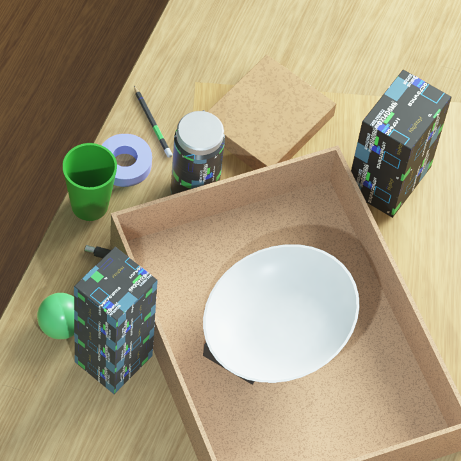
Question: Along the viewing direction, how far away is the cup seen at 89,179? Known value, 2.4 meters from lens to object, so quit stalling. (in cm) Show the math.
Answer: Distance ≈ 240.0 cm (from the question)
Answer: 240.0 cm
